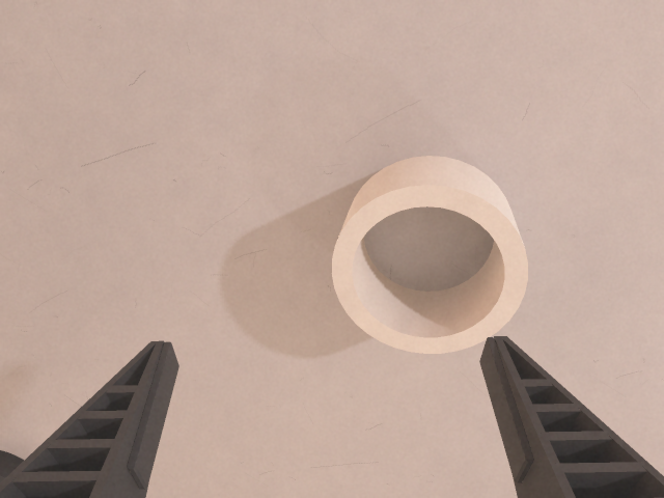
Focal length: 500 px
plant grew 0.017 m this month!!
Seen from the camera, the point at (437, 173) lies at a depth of 0.25 m.
